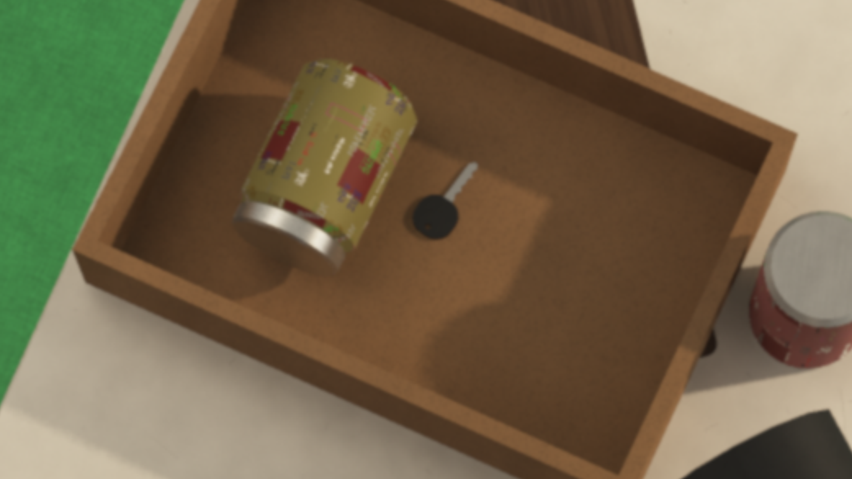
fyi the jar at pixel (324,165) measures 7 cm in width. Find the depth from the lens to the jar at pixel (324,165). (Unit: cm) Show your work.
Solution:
Actual span = 7.0 cm (your figure)
Edge pixels: (267, 138), (380, 194)
Apparent span = √((380 − 267)² + (194 − 138)²) = 126 px
Focal length ≈ 3200 px
Distance = focal length × actual span ÷ apparent span = 3200 × 7.0 ÷ 126 = 177.8 cm
